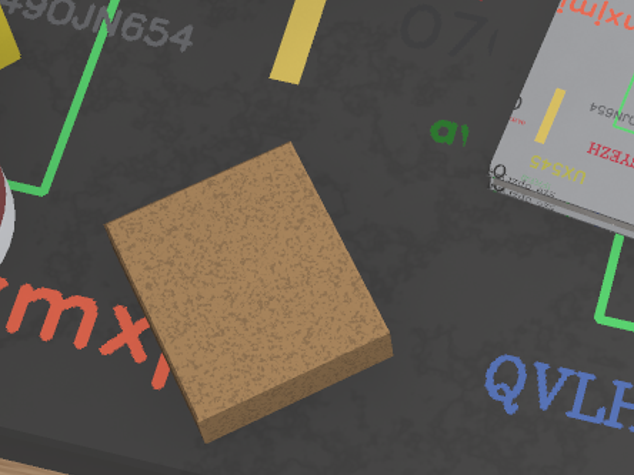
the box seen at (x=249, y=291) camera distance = 74.9 cm
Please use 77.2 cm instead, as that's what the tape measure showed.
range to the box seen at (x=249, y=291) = 77.2 cm
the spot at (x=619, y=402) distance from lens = 76.9 cm
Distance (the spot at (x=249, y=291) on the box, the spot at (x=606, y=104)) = 13.5 cm
